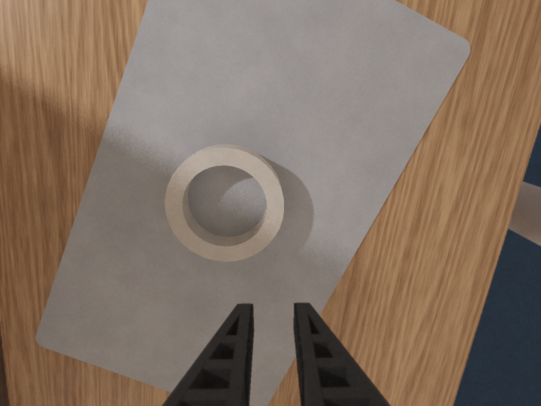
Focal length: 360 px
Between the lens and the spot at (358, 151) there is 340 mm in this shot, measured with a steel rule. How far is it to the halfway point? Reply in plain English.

That comes to 170 mm.

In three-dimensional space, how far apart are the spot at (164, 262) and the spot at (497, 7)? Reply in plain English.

The 3D distance between the spot at (164, 262) and the spot at (497, 7) comes to 382 mm.

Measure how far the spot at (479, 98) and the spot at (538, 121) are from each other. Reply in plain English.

A straight line from the spot at (479, 98) to the spot at (538, 121) would be 62 mm long.

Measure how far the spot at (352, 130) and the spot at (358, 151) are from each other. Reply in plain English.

Measured in 3D, the distance from the spot at (352, 130) to the spot at (358, 151) is 21 mm.

